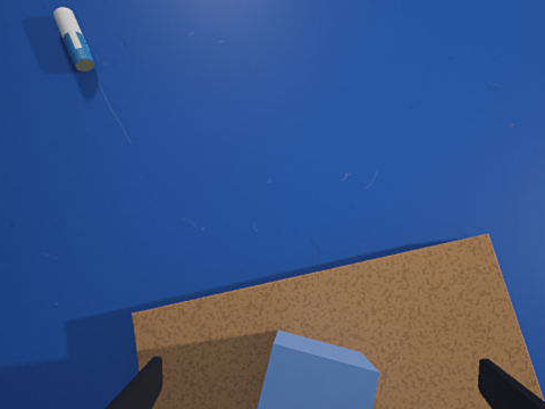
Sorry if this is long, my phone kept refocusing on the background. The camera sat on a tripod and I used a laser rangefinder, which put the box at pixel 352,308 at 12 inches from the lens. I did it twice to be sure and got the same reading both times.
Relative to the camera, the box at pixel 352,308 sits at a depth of 12 inches.
